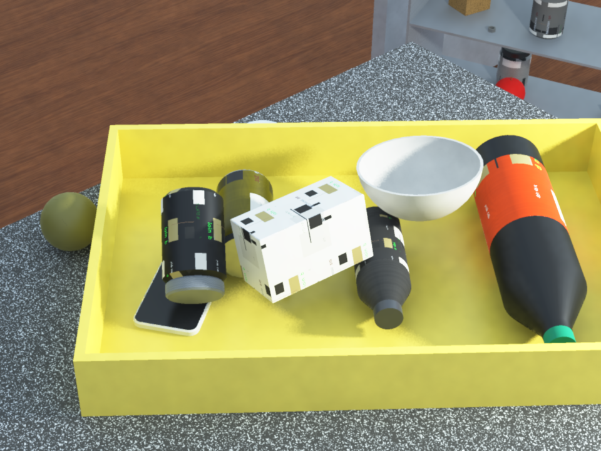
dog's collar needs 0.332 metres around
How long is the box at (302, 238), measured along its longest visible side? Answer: About 0.143 metres
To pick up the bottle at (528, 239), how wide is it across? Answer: About 0.086 metres
